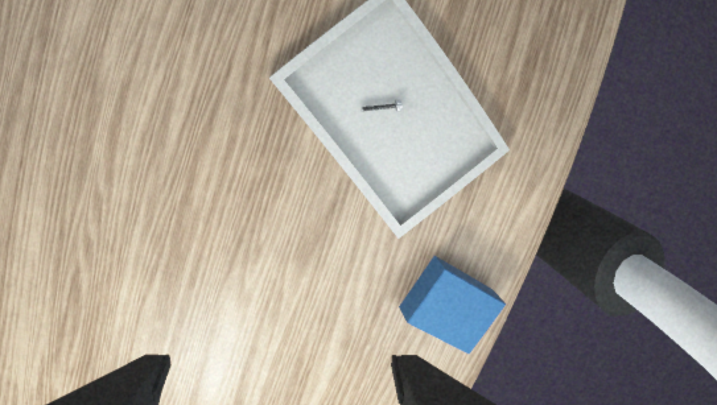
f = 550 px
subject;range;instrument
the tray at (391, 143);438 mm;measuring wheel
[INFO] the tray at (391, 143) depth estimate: 438 mm
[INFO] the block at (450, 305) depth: 454 mm
